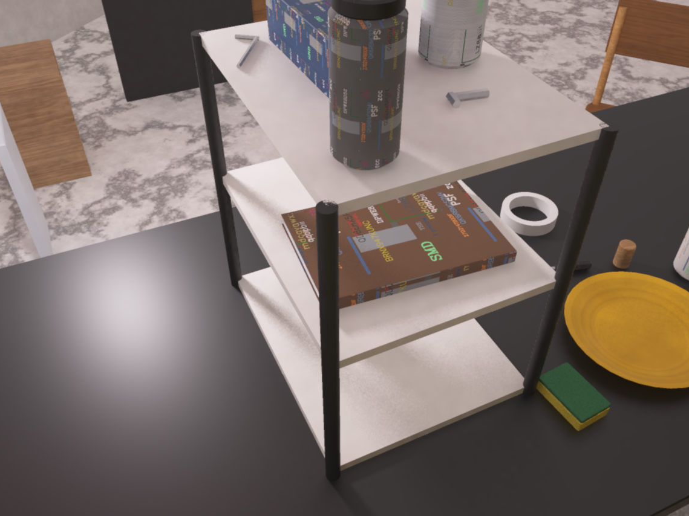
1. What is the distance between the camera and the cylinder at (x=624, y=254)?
110.8 centimetres
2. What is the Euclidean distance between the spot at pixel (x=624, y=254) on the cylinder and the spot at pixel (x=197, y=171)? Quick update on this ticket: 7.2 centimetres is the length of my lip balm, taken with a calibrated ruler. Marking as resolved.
216.8 centimetres
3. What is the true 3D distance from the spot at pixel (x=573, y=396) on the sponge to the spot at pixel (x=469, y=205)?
30 centimetres
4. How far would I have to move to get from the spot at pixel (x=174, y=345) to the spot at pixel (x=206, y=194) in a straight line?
186.9 centimetres
